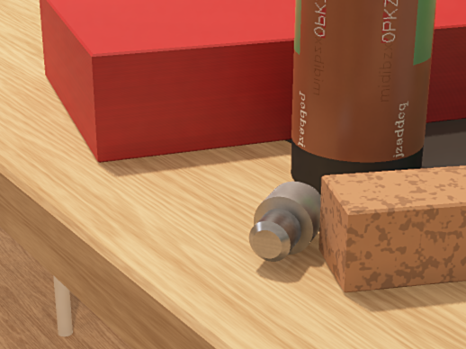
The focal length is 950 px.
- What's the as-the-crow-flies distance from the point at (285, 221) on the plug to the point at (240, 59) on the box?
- roughly 0.108 m
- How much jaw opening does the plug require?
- roughly 0.02 m
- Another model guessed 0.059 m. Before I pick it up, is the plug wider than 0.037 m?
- no
